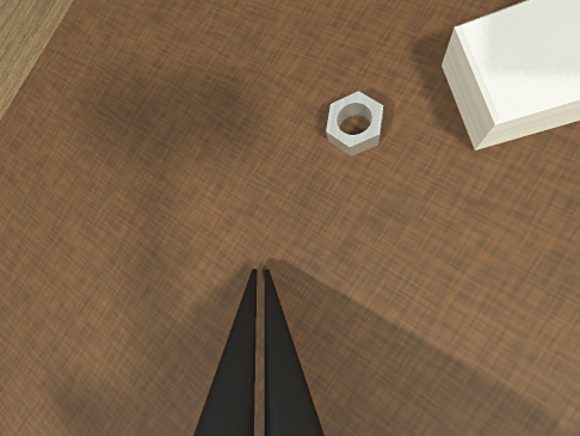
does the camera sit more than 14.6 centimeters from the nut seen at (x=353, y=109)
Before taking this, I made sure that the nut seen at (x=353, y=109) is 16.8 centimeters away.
Yes
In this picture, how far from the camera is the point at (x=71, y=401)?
Roughly 17.9 centimeters
